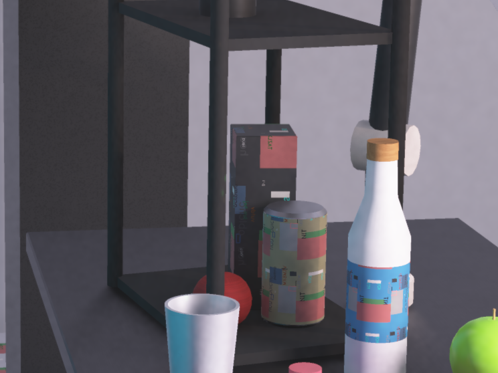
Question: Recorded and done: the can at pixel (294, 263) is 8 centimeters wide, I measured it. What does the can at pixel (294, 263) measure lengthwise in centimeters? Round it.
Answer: 16 centimeters.

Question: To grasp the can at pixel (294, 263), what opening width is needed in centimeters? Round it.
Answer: 8 centimeters.

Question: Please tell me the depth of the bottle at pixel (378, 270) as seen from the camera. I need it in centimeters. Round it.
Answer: 202 centimeters.

